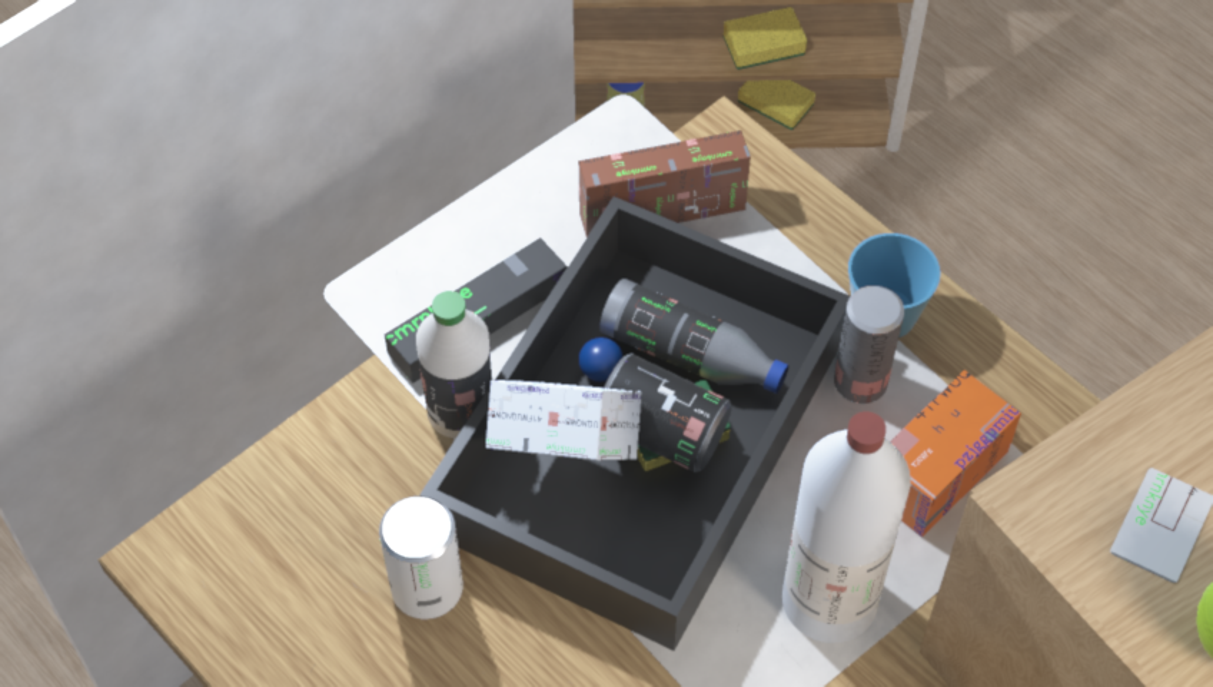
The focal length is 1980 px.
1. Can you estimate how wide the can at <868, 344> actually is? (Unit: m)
About 0.05 m across.
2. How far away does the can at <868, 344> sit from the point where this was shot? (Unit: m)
Depth: 1.84 m.
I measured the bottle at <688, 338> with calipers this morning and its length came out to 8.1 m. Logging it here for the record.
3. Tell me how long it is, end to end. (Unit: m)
Roughly 0.19 m. The 8.1 m figure must have the wrong number or unit.
